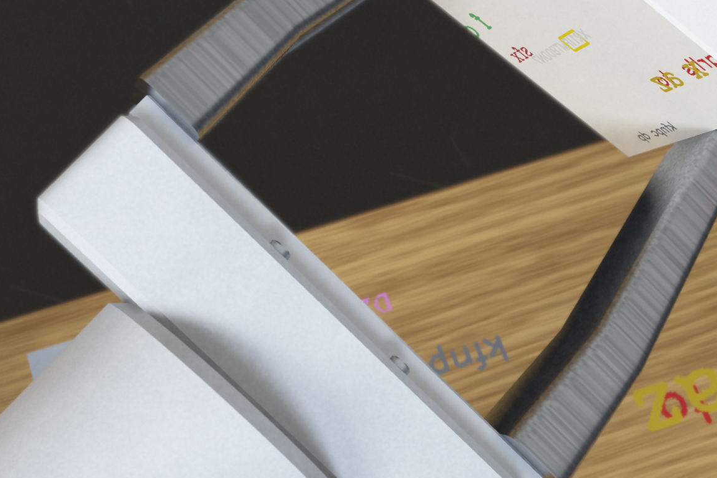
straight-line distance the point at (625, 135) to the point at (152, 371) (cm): 14.2
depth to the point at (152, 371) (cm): 23.2
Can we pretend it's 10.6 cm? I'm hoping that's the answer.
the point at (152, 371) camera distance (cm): 23.2
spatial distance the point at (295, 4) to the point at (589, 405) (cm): 10.3
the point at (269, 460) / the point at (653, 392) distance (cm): 29.7
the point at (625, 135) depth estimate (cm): 31.4
